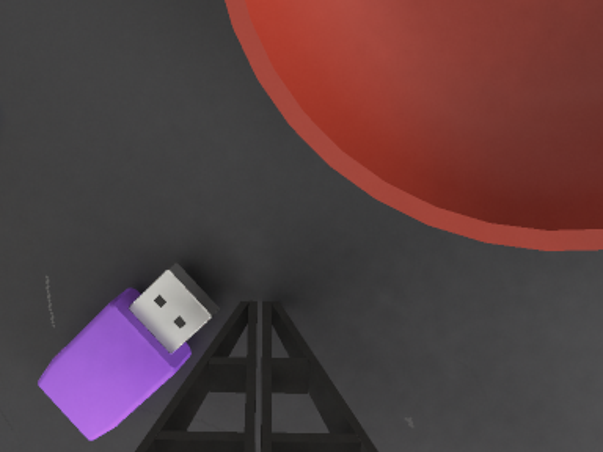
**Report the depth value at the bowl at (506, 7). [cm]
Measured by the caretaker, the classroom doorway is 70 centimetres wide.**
13 centimetres

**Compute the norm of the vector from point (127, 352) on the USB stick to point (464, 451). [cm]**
6.4 centimetres

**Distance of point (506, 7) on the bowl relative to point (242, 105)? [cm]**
4.8 centimetres

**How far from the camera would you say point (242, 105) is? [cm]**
14.8 centimetres

